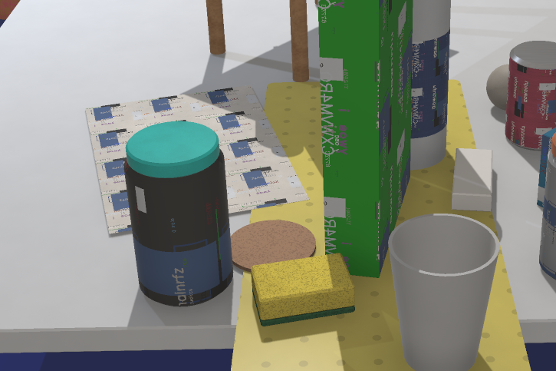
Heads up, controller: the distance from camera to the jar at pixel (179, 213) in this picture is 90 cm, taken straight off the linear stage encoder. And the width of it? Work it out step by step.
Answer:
Depth ≈ 90.0 cm (given)
Edges: (130, 219), (227, 208)
Span in pixels = √((227 − 130)² + (219 − 208)²) = 98 px
Focal length ≈ 1060 px
True span = depth × span in pixels / focal length = 90.0 × 98 / 1060 = 8.3 cm
